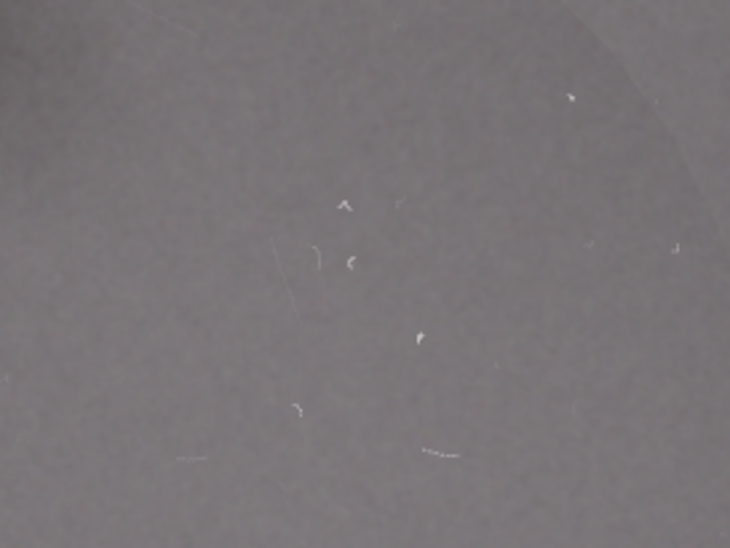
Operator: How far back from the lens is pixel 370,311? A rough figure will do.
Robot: 6 in
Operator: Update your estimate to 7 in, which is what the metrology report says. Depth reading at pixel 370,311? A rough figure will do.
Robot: 7 in
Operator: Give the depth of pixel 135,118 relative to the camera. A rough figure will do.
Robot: 7 in
